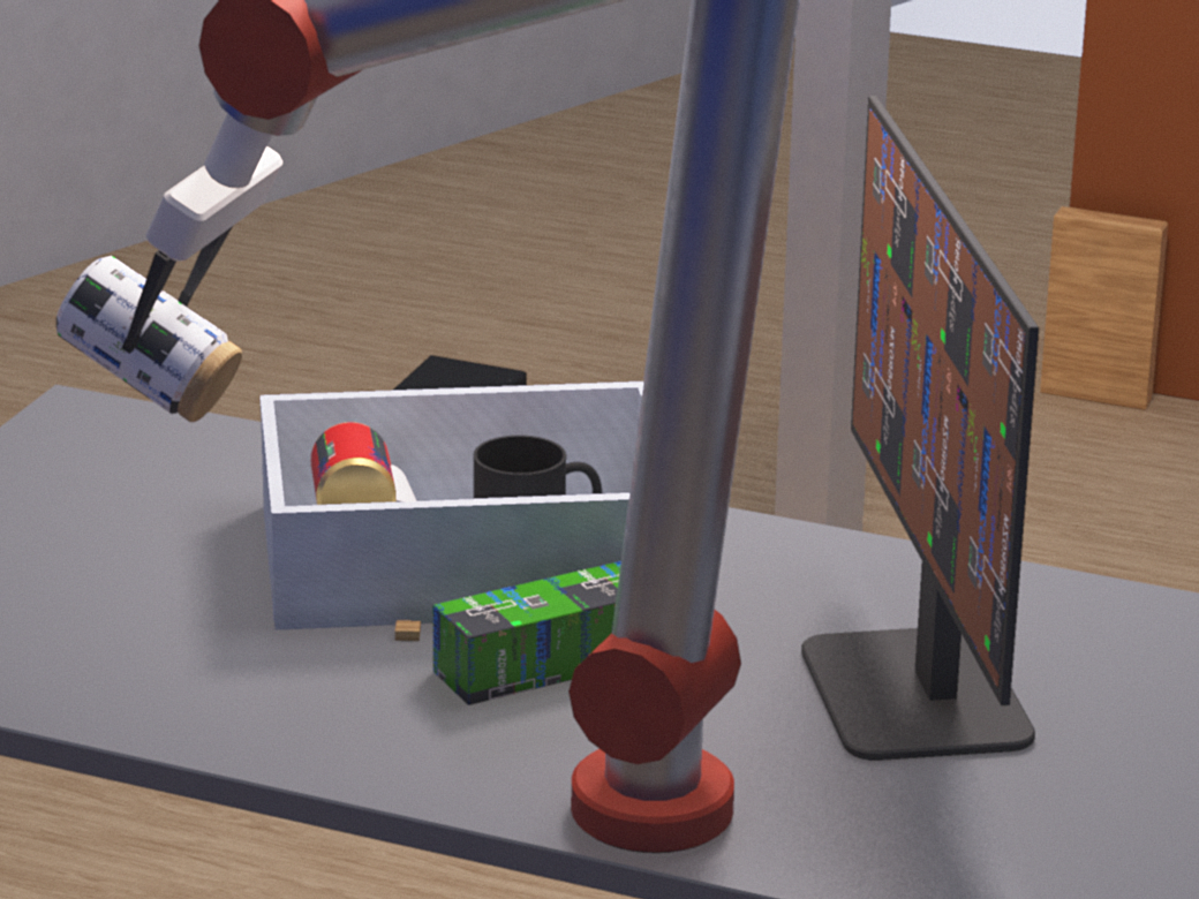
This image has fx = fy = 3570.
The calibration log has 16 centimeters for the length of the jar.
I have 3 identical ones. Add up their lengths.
48 centimeters
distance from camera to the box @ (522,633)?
324 centimeters
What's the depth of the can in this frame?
335 centimeters
